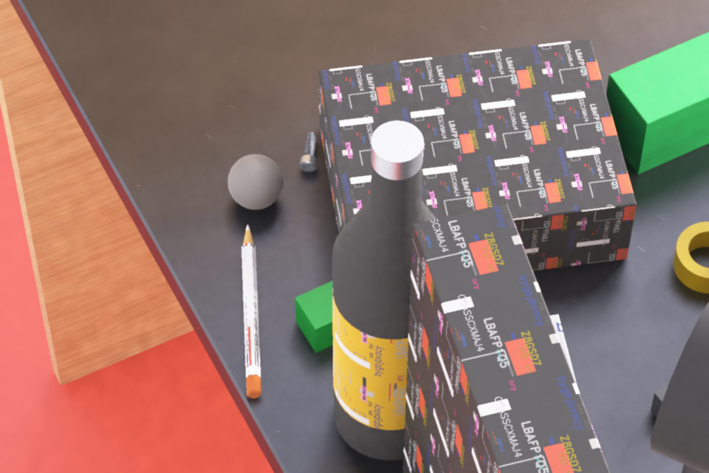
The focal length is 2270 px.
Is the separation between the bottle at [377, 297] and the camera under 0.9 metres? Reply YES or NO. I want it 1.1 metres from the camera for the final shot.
NO
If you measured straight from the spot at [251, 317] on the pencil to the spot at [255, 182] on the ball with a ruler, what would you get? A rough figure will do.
About 0.1 metres, straight-line.
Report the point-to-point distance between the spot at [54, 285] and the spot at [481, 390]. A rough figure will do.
The distance is about 1 metre.
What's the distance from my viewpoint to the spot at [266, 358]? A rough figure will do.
I'd estimate 1.6 metres.
